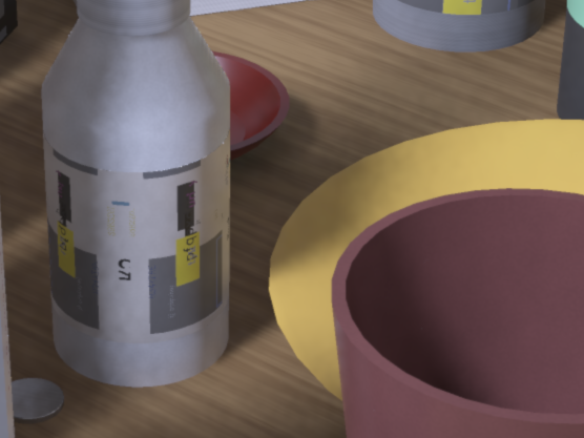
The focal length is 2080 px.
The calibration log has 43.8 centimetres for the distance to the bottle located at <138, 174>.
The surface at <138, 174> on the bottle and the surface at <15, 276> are 7.9 centimetres apart.
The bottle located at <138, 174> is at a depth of 43.8 centimetres.
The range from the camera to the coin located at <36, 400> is 45.9 centimetres.
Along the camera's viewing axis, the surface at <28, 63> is 59.9 centimetres out.
